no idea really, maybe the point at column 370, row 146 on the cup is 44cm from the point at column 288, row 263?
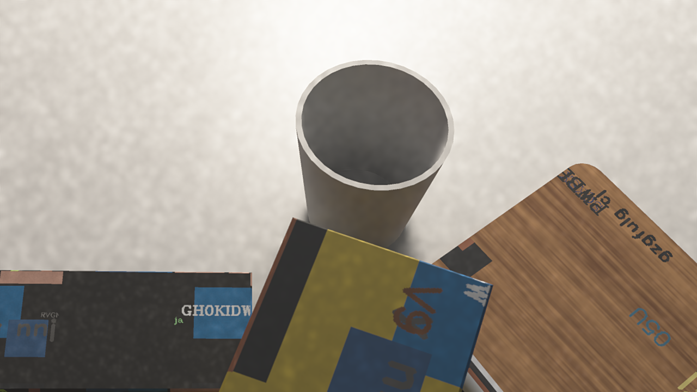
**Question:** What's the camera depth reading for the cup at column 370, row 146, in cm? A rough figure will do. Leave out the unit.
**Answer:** 66

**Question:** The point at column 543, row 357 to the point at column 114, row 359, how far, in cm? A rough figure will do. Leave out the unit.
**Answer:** 23

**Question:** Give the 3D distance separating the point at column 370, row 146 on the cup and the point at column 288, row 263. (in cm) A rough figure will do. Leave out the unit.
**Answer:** 34

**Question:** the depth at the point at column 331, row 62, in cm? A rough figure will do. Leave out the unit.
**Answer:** 72

